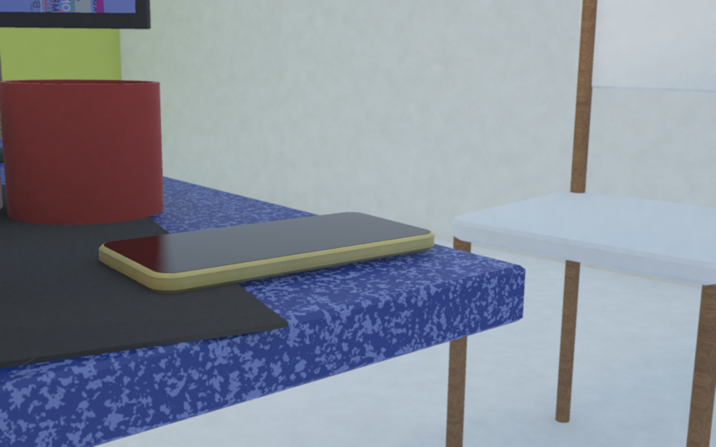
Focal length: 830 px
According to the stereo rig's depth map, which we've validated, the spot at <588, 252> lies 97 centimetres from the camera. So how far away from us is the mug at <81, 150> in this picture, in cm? 39.2 centimetres
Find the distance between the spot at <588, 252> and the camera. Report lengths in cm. 97 centimetres
